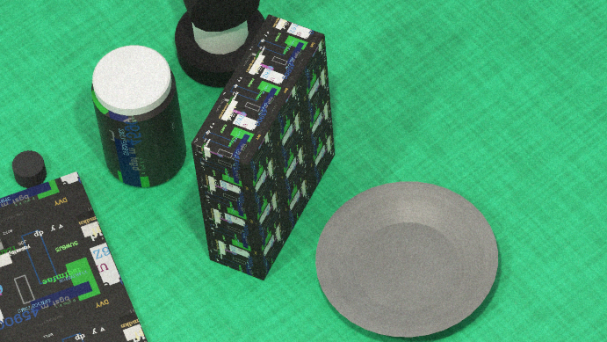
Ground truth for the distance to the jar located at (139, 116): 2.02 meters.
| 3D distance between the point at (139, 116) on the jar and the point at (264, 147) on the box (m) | 0.12 |
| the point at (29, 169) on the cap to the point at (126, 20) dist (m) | 0.16 |
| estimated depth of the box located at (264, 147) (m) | 1.94 |
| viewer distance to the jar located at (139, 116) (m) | 2.02 |
